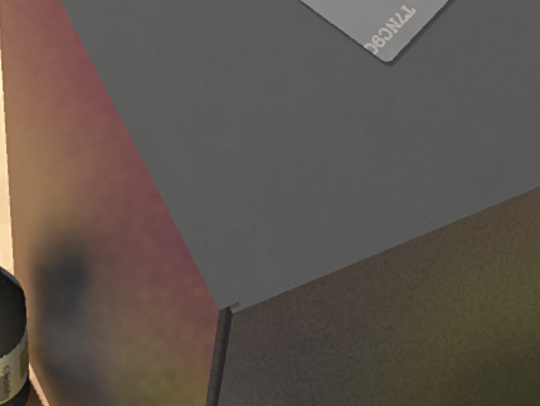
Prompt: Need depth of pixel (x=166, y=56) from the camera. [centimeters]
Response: It's roughly 93.6 centimetres from the lens.

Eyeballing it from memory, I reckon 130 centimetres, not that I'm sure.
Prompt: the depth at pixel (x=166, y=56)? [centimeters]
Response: Estimated at 93.6 centimetres.

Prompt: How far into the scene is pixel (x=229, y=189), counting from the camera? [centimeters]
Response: I'd estimate 90.8 centimetres.

